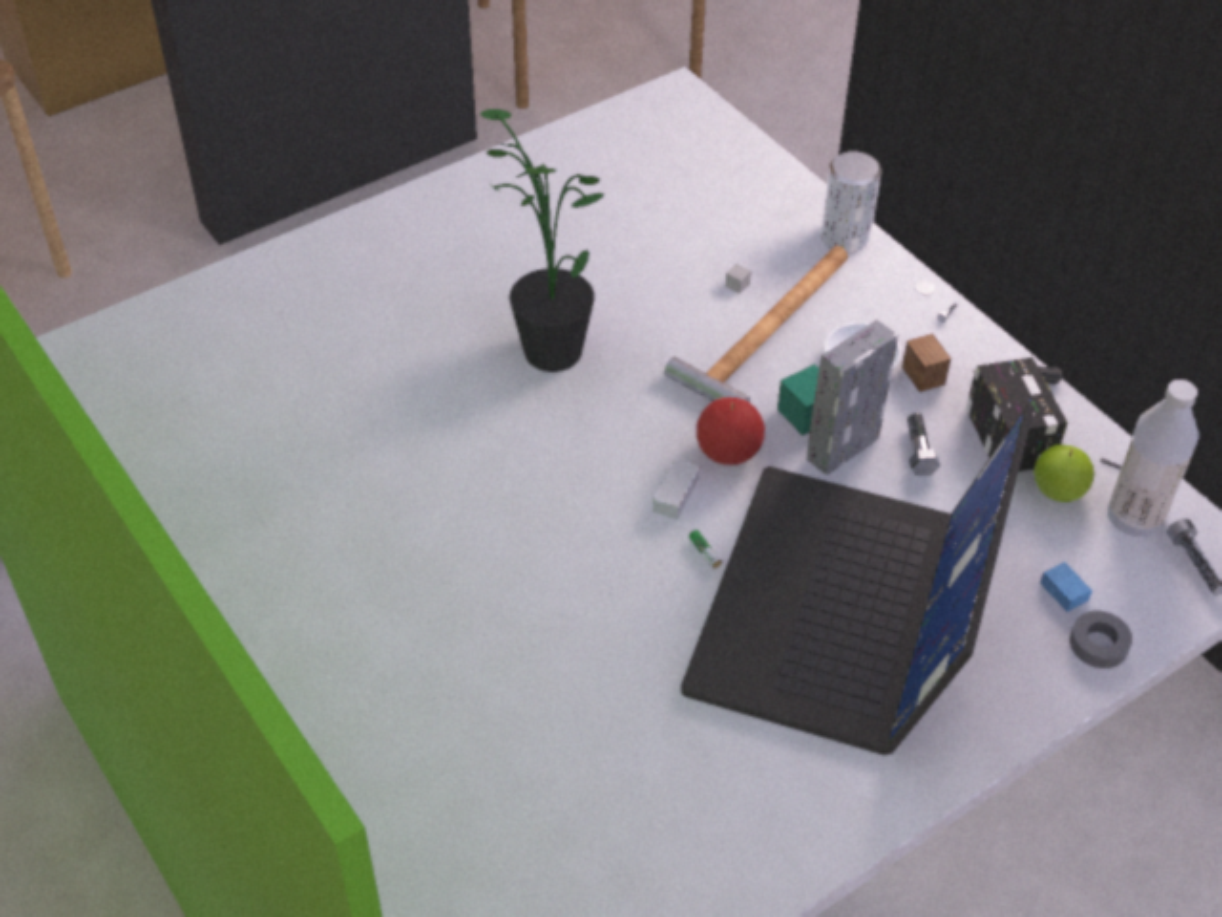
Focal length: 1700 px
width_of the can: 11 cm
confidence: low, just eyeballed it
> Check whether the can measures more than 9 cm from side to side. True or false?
False.
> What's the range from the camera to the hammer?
211 cm.
